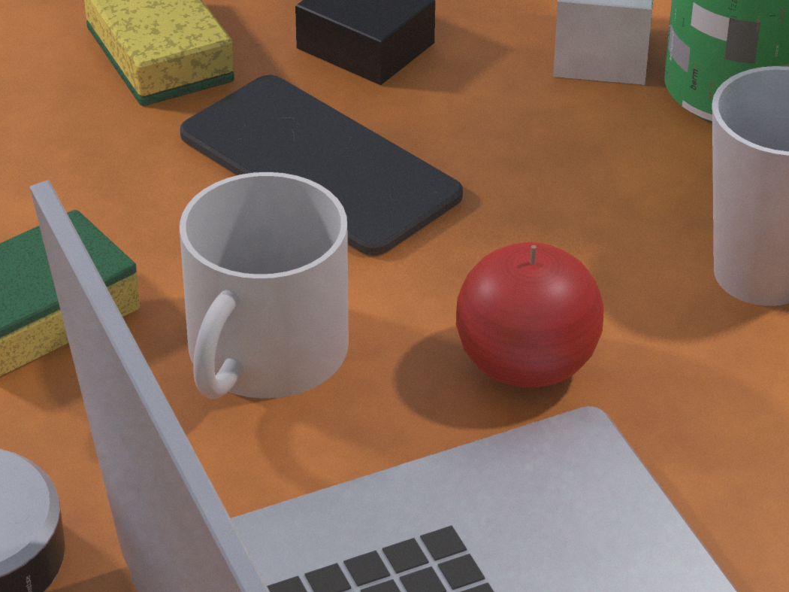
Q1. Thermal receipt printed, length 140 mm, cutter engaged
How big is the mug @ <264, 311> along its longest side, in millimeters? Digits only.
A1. 112

